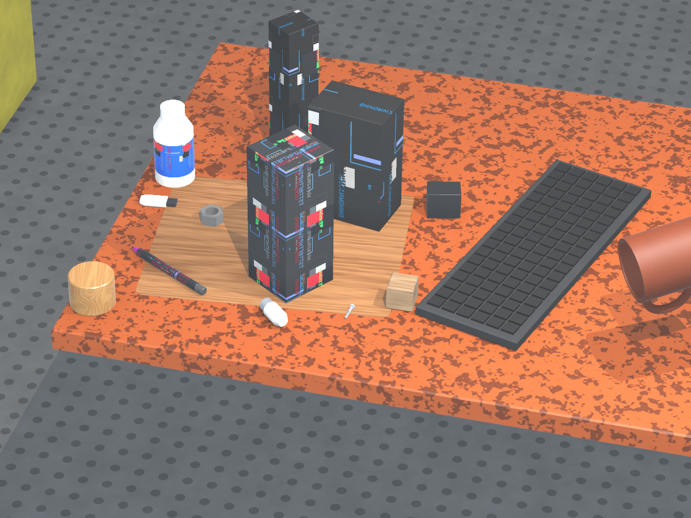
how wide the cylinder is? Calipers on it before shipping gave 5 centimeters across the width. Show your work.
True span = 5.0 cm (given)
Answer: 5.0 cm
